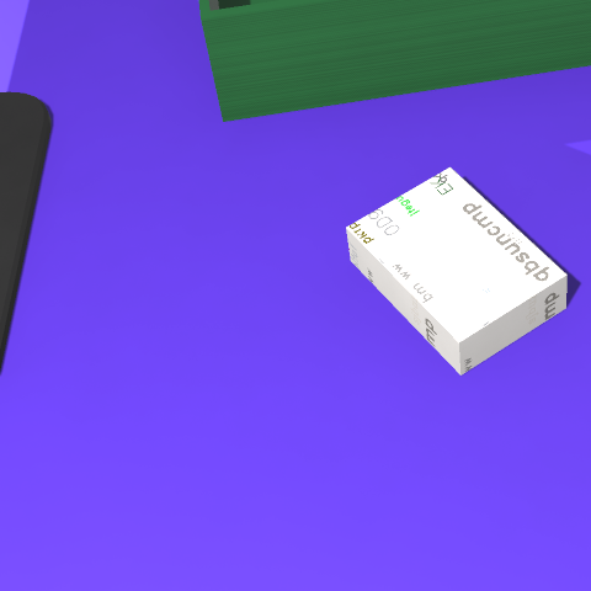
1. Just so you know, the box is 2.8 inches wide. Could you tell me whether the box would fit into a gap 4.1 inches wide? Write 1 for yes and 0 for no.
1
